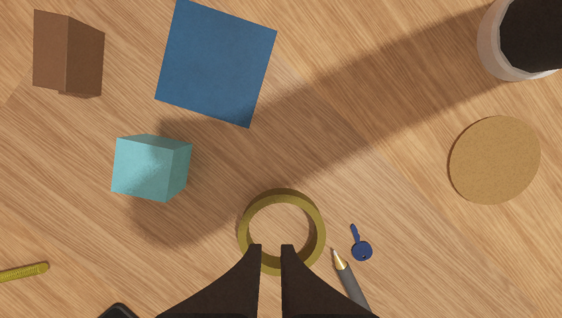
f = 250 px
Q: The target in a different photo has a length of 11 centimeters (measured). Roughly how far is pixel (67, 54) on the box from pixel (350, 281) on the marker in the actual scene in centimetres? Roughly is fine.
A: 35
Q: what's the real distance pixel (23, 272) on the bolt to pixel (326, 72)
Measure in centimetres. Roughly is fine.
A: 40
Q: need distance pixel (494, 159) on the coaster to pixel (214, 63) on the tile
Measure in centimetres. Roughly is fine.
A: 32
